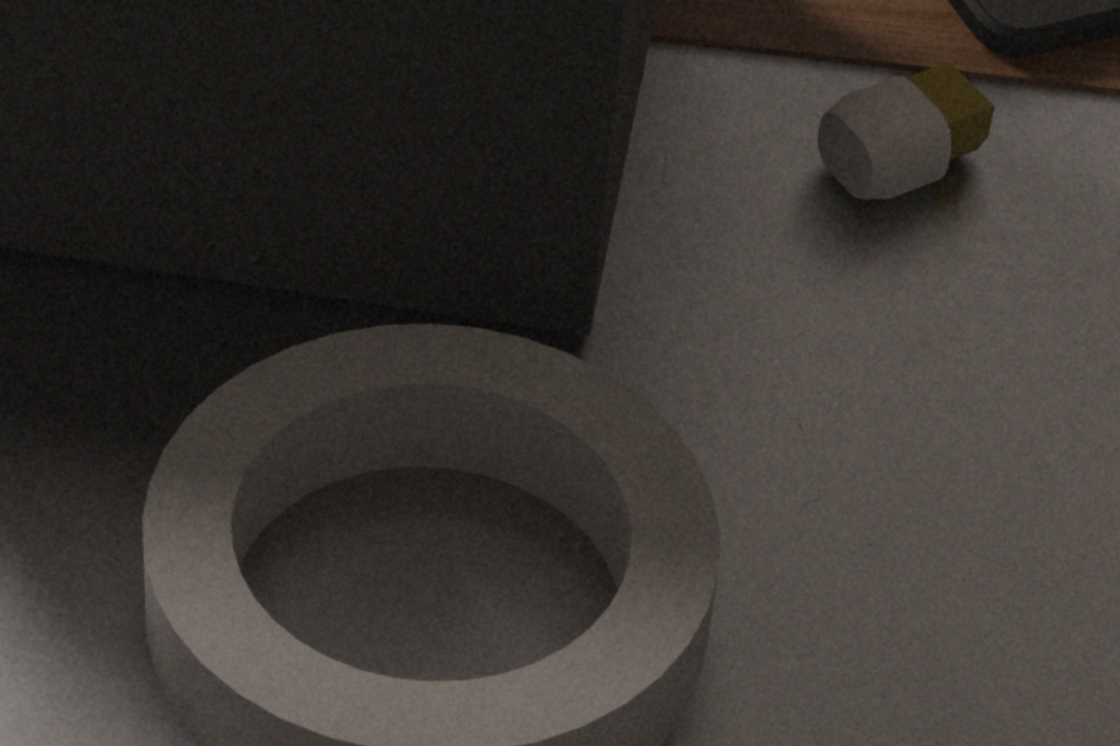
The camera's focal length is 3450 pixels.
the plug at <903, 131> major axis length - 4 cm
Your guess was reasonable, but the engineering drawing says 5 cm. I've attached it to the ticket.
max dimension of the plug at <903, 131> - 5 cm
